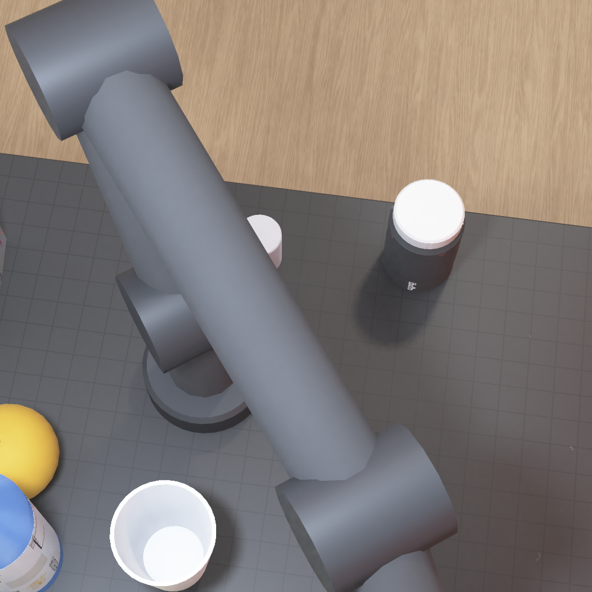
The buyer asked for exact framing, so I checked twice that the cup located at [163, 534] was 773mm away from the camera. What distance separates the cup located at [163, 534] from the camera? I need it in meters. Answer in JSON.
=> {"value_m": 0.773}
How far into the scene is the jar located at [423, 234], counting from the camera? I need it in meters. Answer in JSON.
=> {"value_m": 0.766}
